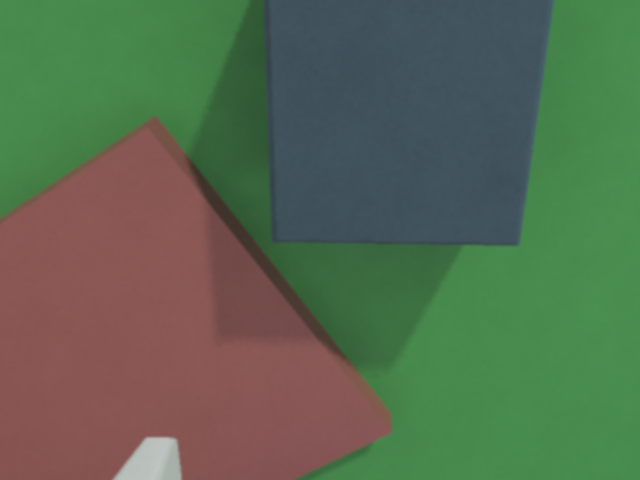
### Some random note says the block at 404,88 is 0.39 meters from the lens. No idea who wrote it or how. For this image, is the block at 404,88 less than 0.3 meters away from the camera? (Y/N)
Y

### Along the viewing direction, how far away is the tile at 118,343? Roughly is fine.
0.18 meters

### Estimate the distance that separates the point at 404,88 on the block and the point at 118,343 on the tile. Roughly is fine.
0.1 meters

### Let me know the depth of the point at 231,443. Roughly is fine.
0.2 meters

